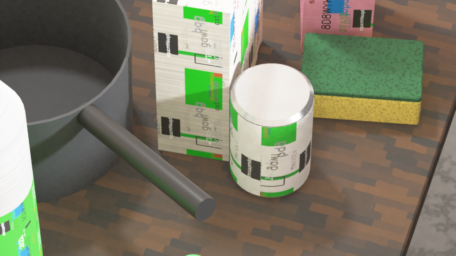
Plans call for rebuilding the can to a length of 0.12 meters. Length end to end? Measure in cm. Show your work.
Depth: about 174.0 cm
Edge pixels: (271, 197), (272, 63)
Span in the image = sqrt((272 - 271)^2 + (197 - 63)^2) = 134 px
Focal length: about 1930 px
Actual span = depth * span in the image / focal length = 174.0 * 134 / 1930 = 12.1 cm
